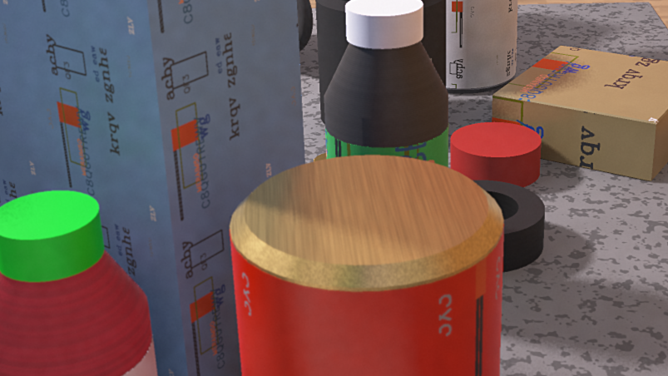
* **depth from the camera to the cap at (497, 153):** 54.7 centimetres
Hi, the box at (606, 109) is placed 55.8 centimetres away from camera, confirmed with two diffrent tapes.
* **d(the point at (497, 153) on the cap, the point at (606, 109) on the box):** 6.3 centimetres
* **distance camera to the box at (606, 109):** 55.8 centimetres
